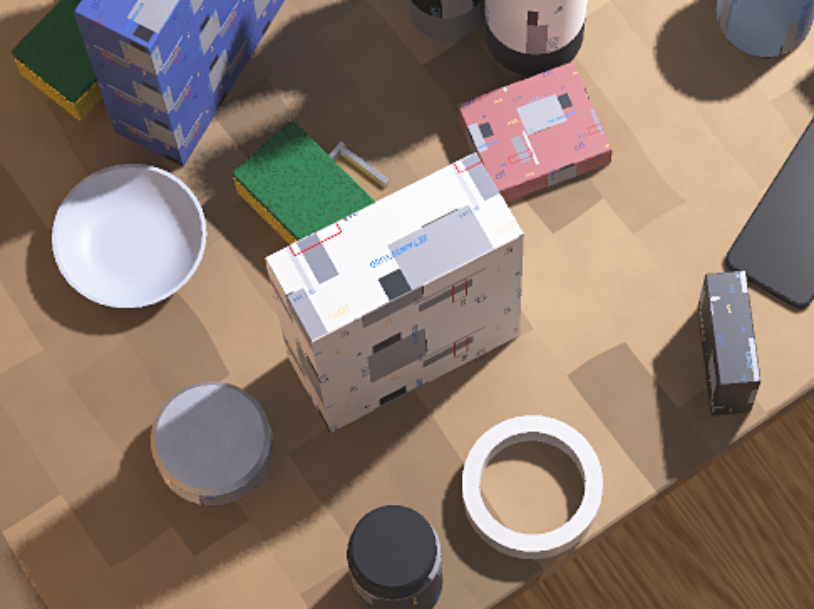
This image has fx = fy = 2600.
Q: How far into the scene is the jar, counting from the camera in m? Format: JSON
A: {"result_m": 1.74}
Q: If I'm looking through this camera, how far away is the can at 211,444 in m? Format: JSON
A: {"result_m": 1.84}
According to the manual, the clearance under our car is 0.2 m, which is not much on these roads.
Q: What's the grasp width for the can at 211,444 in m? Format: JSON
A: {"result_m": 0.09}
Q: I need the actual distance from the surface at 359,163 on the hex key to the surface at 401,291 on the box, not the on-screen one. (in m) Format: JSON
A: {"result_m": 0.27}
